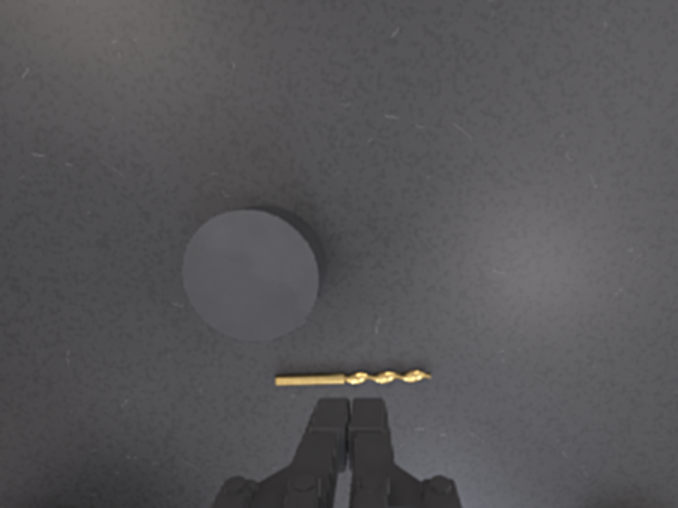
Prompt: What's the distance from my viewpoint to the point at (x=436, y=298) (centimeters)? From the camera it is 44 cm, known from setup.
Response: 44 cm

